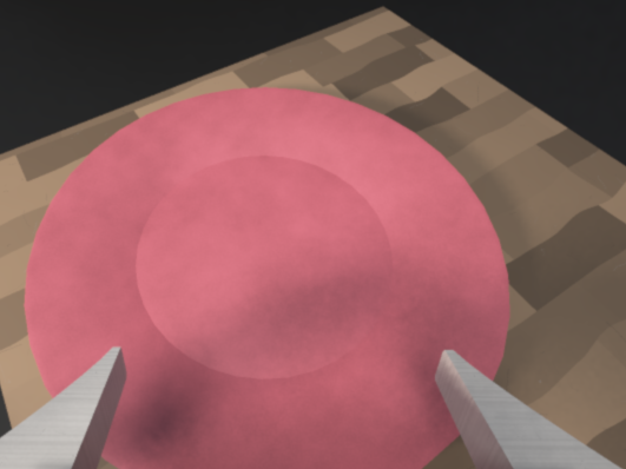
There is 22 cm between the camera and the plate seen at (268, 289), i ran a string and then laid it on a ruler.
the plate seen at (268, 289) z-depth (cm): 22
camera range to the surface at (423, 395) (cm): 19.1
